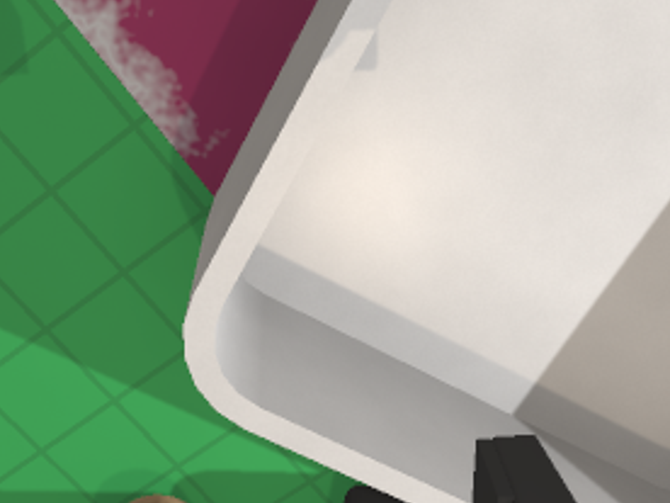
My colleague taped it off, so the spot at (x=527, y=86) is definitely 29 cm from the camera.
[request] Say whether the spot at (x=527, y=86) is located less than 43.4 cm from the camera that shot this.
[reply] Yes
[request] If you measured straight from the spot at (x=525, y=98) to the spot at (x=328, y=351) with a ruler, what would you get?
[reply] 10.1 cm
